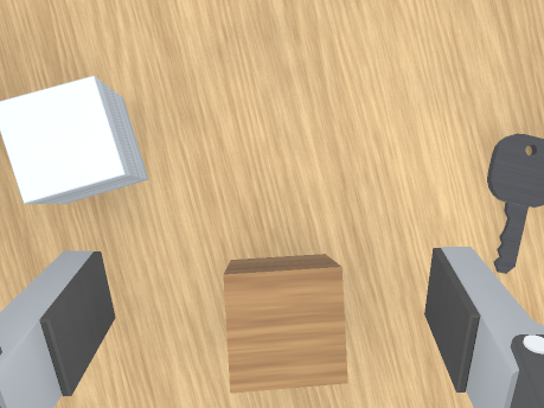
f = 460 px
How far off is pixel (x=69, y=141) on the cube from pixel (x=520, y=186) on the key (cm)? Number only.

13.9

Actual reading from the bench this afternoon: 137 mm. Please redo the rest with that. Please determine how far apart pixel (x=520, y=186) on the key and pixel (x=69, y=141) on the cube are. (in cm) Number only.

13.7

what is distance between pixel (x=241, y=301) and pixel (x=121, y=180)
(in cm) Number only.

4.9

